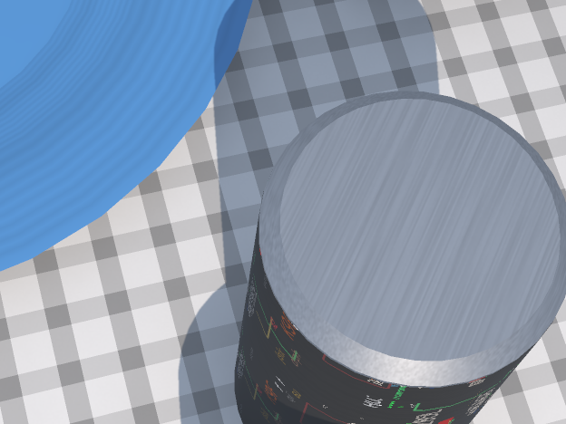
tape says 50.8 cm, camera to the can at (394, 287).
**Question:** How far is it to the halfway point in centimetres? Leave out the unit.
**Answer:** 25.4

